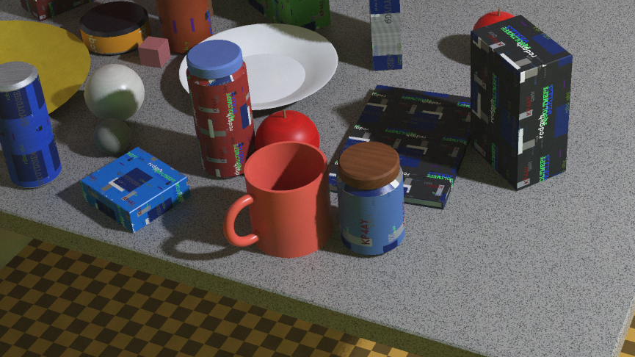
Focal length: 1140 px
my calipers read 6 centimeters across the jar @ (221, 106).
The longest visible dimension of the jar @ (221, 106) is 15 centimeters.
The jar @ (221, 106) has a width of 6 centimeters.
